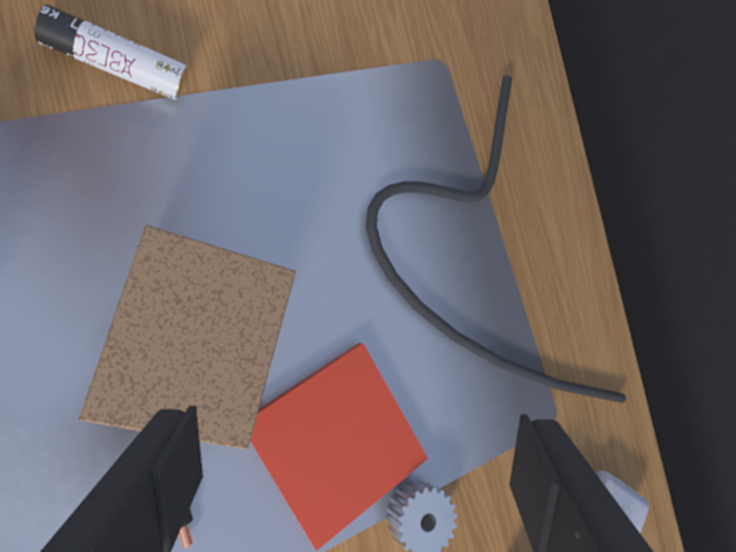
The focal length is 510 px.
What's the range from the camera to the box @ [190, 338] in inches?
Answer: 7.8 in
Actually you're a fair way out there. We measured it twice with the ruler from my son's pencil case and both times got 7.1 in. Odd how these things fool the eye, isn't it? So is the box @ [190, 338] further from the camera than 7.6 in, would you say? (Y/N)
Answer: N
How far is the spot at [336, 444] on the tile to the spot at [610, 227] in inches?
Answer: 17.6 in
